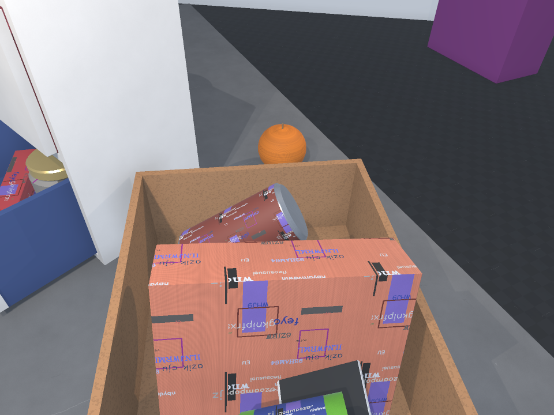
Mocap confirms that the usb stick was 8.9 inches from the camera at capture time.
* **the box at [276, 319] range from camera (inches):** 14.1
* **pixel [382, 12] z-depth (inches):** 126.6
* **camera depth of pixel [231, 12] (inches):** 128.2
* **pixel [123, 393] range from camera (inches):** 15.8
